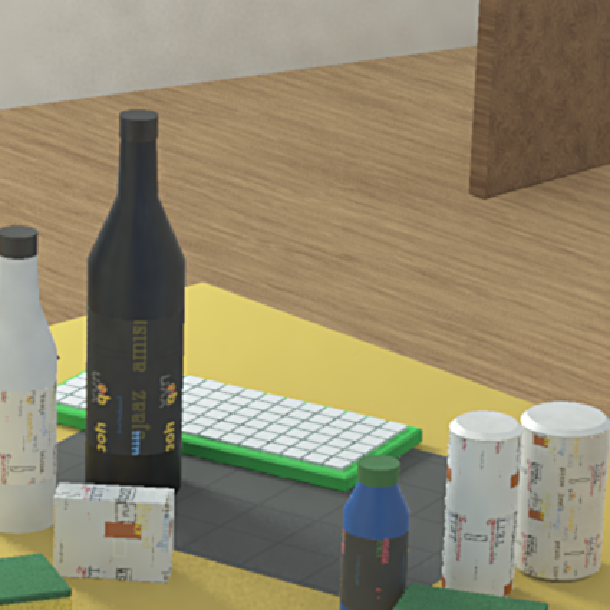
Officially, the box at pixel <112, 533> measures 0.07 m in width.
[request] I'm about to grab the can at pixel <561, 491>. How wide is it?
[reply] 0.05 m
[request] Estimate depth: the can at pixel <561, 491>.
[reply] 2.23 m
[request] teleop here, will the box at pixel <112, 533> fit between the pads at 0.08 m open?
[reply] yes
